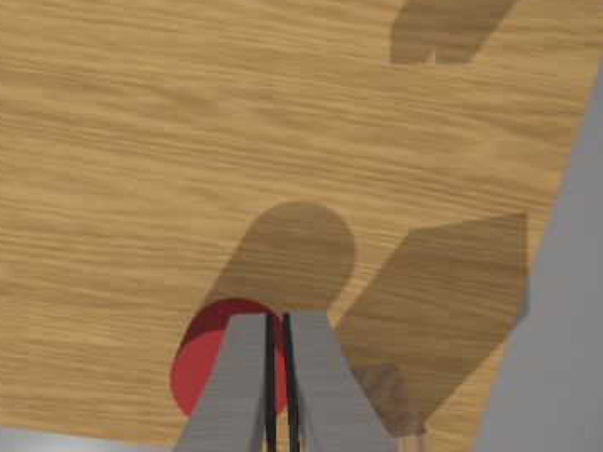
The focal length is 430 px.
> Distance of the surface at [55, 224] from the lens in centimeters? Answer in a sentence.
It's about 15.4 cm away.
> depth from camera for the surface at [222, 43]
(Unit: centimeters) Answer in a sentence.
It's about 14.2 cm away.
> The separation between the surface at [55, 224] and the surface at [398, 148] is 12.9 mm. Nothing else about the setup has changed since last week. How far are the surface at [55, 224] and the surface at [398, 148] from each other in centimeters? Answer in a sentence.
12.9 mm can't be right. It looks like about 12.9 cm.
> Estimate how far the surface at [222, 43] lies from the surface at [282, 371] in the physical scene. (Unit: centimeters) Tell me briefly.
Just about 11.3 cm.
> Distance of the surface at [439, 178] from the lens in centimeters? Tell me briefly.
Somewhere near 15.8 cm.
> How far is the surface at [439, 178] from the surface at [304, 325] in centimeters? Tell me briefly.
Looks like 8.1 cm.
